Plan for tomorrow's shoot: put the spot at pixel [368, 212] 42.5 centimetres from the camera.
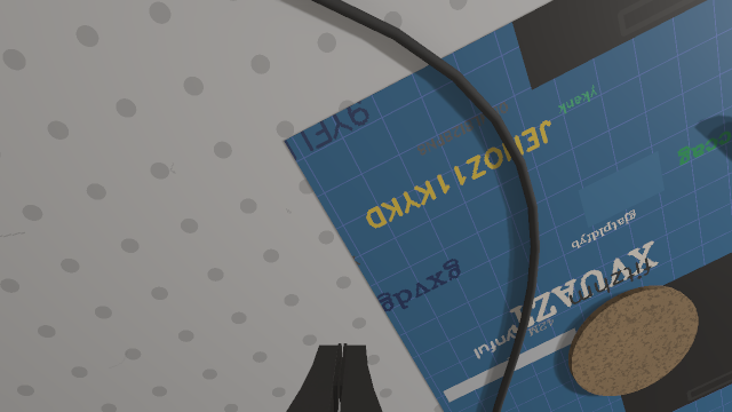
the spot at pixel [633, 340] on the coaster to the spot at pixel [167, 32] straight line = 32.6 centimetres.
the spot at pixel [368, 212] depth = 23.2 centimetres.
